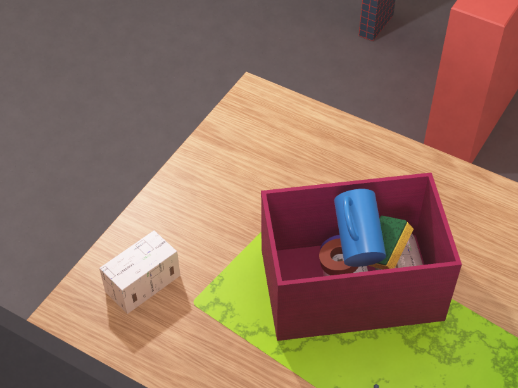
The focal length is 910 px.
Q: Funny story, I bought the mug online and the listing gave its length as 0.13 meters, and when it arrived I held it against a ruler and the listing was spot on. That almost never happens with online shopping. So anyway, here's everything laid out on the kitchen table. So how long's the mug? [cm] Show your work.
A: Actual size = 13.0 cm (given)
There's nothing to calculate: the length is 13.0 cm.
